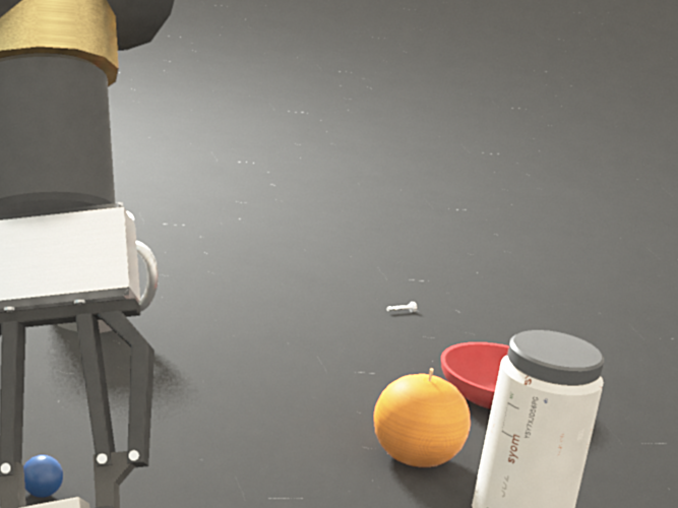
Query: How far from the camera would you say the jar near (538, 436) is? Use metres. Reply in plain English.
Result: Roughly 1.31 m.
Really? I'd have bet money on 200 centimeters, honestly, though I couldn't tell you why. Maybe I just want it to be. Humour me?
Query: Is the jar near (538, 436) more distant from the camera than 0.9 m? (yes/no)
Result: yes
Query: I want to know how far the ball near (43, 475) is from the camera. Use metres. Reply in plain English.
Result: Roughly 1.27 m.
